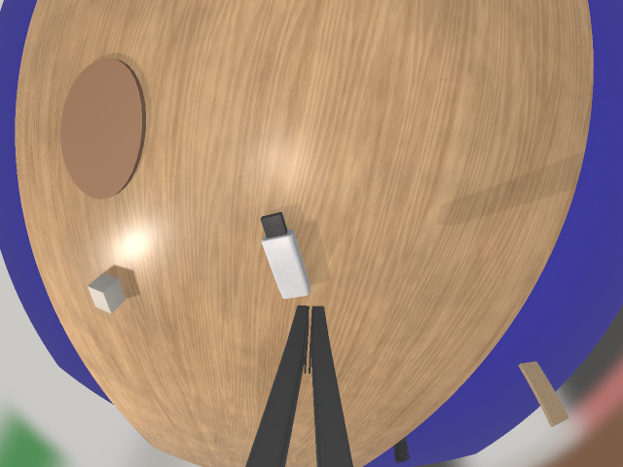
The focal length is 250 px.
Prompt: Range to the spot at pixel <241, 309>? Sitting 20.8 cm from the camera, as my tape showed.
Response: 20.8 cm

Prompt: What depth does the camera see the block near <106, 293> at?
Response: 18.8 cm

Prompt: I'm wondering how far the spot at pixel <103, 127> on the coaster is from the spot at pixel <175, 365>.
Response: 28.6 cm

